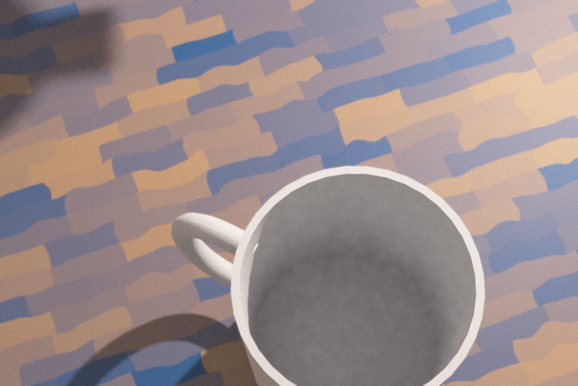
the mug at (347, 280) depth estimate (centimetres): 42.8
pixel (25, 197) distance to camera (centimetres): 45
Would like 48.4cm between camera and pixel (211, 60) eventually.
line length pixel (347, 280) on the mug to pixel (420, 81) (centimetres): 11.4
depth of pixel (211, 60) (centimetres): 47.5
